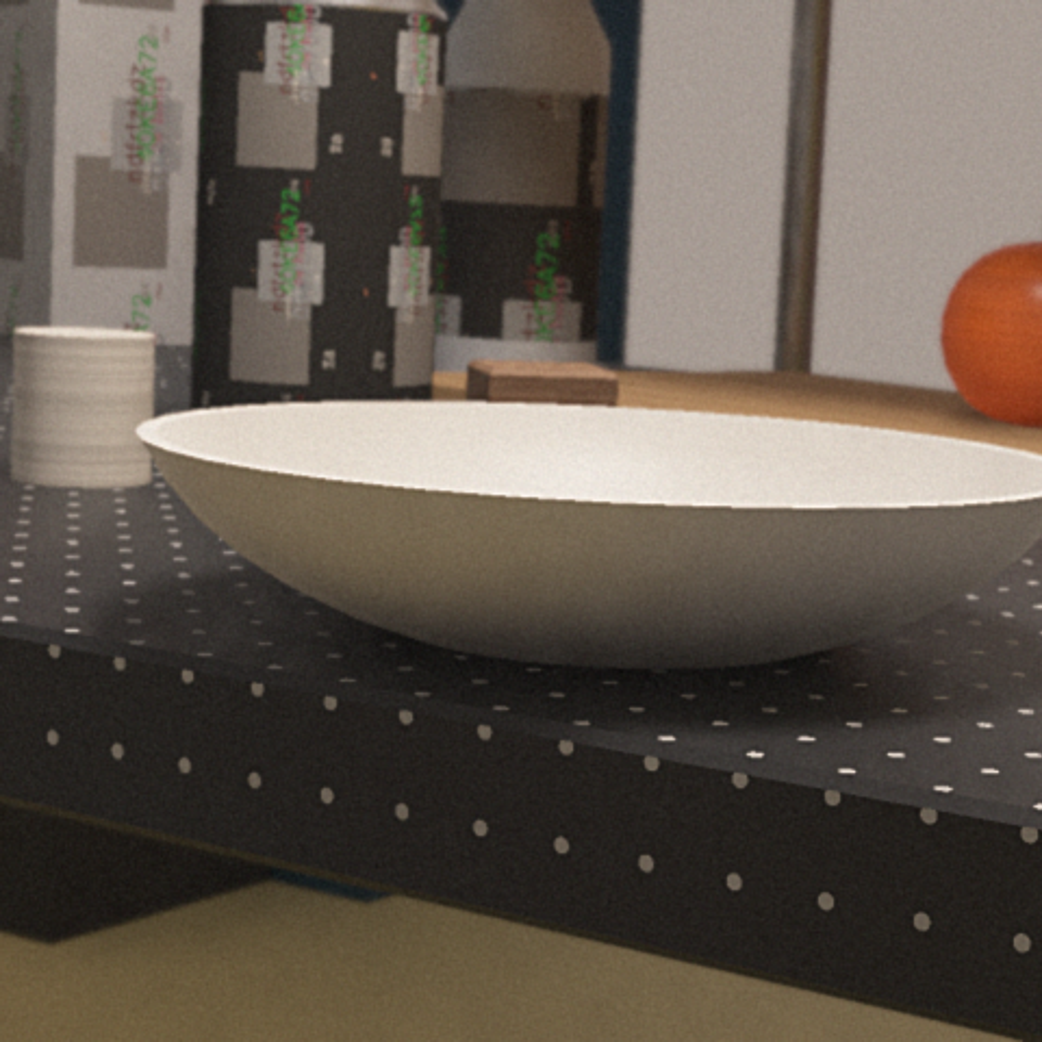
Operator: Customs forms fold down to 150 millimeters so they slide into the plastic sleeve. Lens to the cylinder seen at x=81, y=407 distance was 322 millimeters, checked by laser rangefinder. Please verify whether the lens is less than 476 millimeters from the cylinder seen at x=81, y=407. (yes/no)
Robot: Yes
